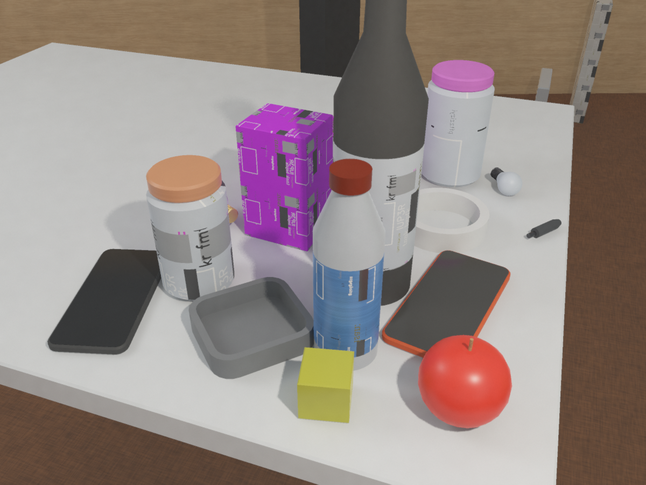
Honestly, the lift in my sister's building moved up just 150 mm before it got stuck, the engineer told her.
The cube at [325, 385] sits 439 mm from the camera.
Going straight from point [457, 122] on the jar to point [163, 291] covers 371 mm.
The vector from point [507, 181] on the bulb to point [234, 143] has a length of 369 mm.
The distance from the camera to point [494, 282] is 584 mm.
